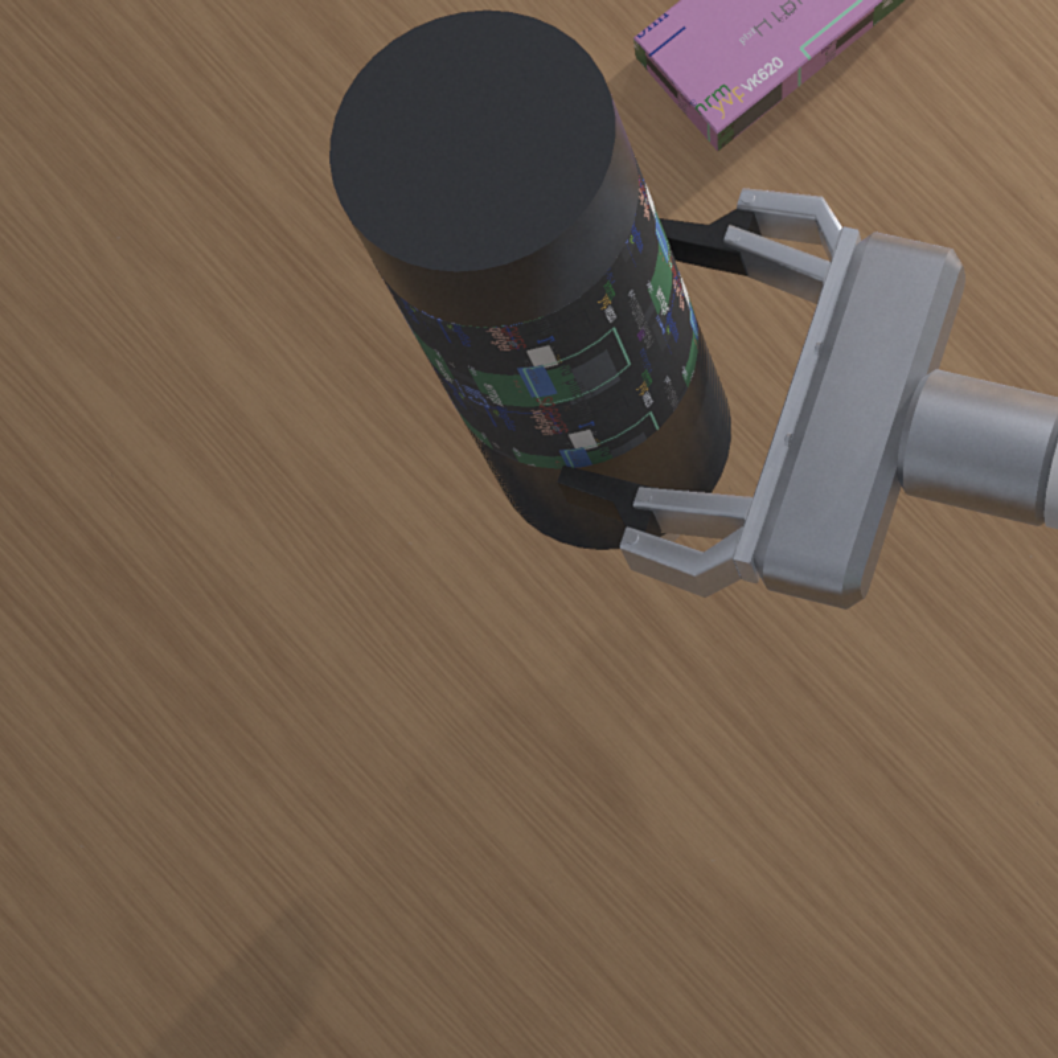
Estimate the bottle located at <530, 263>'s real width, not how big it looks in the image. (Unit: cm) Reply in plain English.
It measures about 8.5 cm.
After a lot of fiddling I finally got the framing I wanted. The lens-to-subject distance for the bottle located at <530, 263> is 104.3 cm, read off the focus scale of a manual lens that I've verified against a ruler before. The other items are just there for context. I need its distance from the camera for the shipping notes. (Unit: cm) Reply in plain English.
104.3 cm from the camera.
